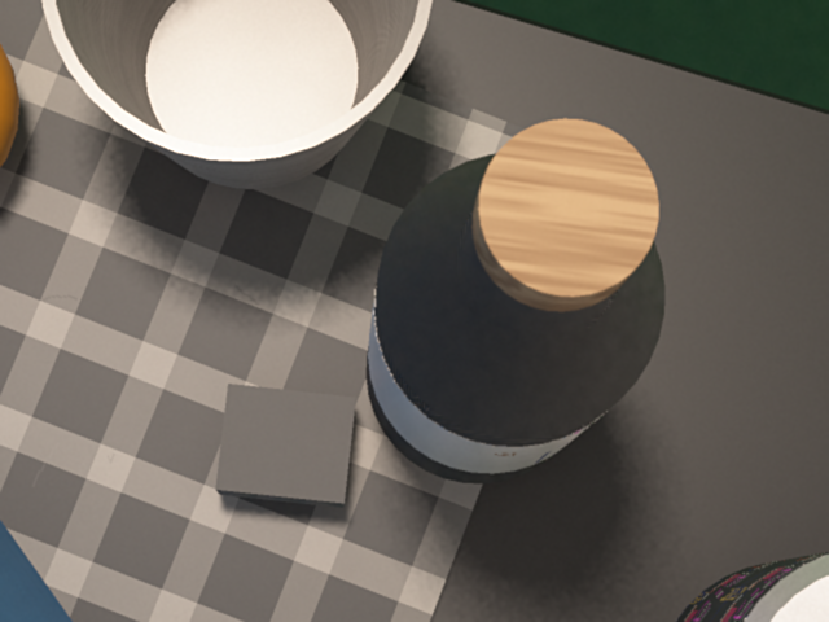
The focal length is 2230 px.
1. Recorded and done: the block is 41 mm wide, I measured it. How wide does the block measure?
41 mm.
